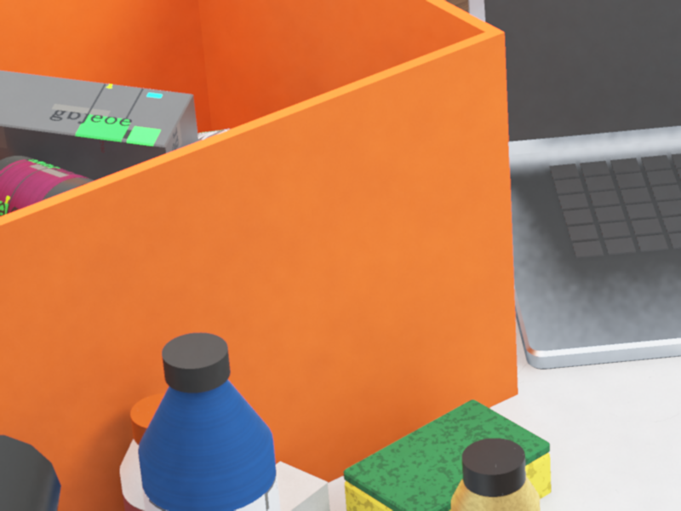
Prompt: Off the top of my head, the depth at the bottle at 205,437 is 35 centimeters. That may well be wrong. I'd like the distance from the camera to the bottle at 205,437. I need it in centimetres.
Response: 118 centimeters

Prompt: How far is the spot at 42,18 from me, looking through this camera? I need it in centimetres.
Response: 152 centimeters

